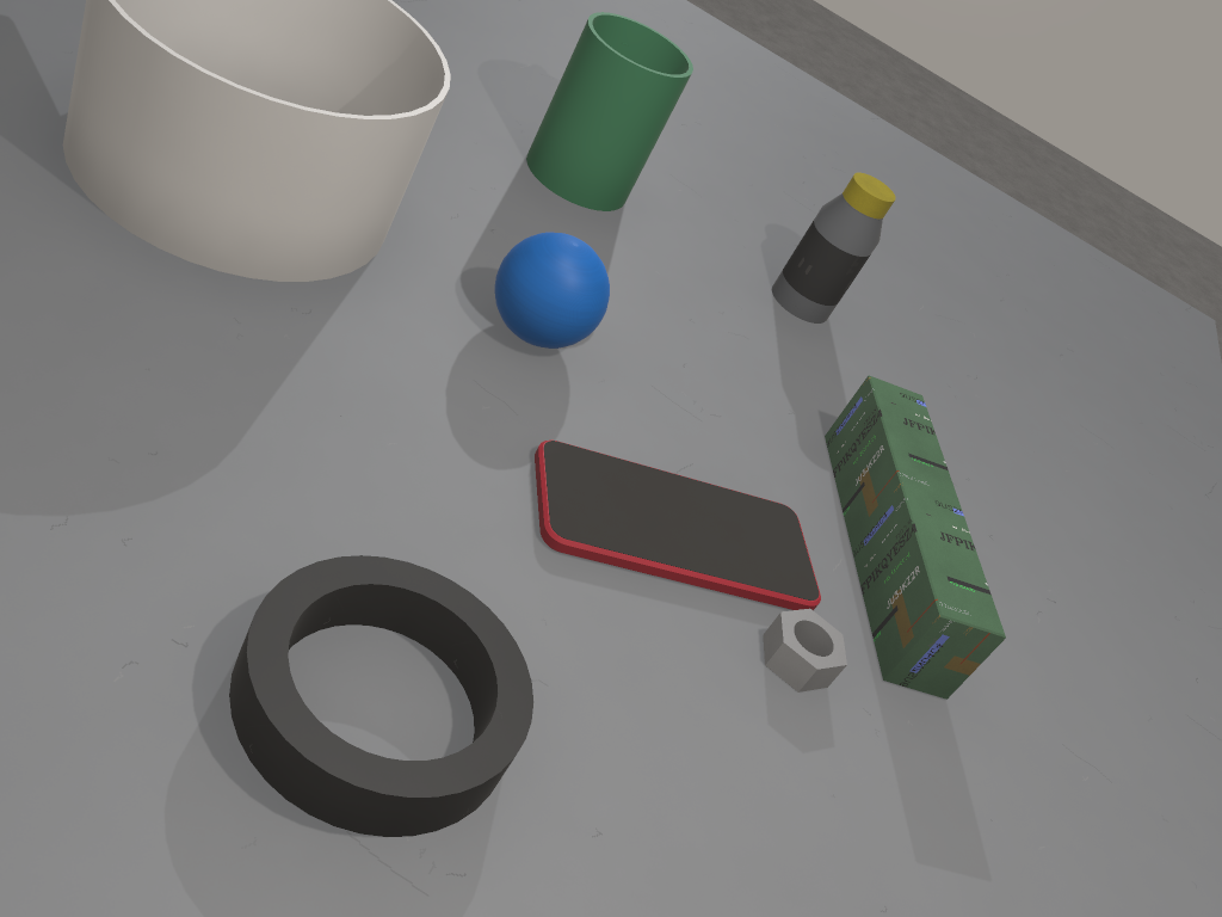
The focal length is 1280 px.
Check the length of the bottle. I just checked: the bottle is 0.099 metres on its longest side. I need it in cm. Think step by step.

Actual size ~ 9.9 cm (given)
So the length is 9.9 cm.
